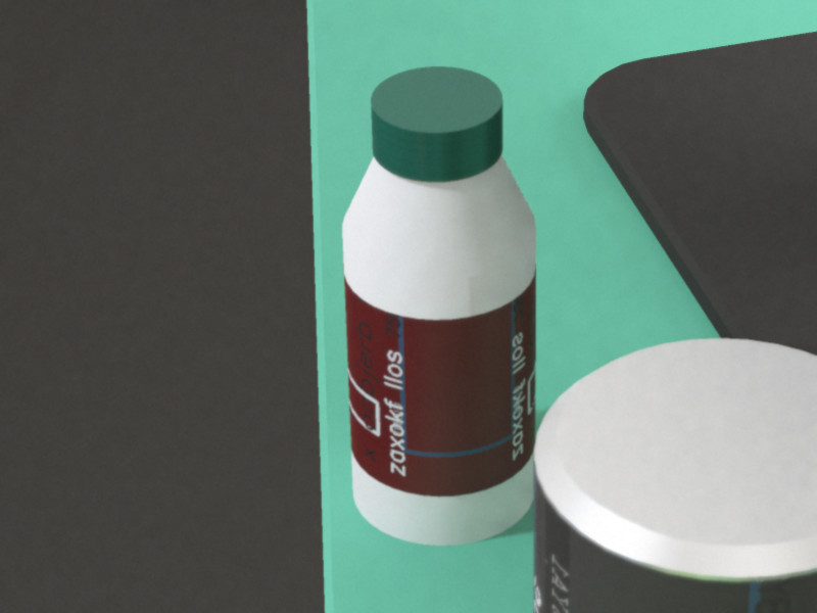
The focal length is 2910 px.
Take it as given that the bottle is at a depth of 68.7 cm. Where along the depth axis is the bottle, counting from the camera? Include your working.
Depth = 68.7 cm (given)
Answer: 68.7 cm
